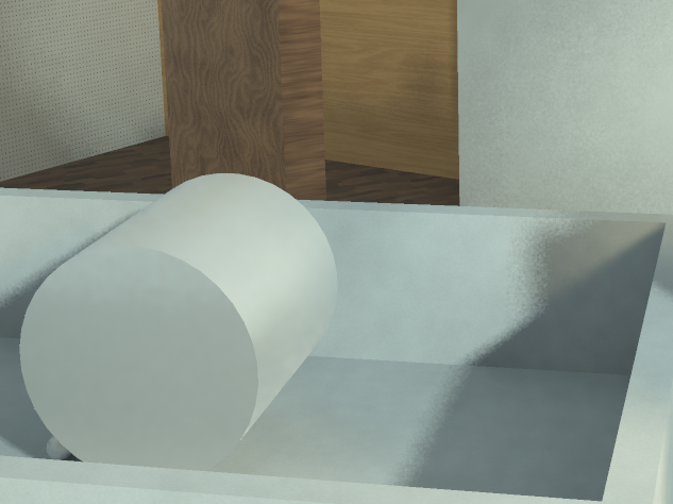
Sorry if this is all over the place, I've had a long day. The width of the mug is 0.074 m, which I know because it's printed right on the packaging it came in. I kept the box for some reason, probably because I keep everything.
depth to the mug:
0.465 m.
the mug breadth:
0.074 m.
